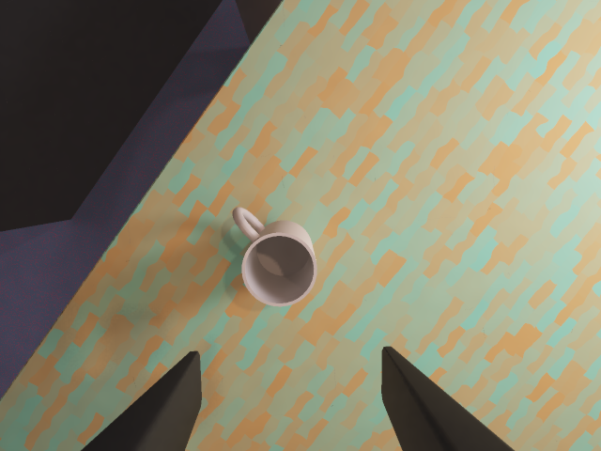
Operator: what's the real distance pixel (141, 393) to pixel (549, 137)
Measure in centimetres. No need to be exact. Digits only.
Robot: 58
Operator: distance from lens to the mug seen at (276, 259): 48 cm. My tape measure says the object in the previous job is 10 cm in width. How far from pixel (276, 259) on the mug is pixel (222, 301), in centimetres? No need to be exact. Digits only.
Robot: 8
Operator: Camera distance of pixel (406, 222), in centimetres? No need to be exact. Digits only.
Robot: 48
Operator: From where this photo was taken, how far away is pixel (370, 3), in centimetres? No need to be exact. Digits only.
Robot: 45
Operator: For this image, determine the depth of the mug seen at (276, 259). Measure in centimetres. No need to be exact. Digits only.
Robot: 48
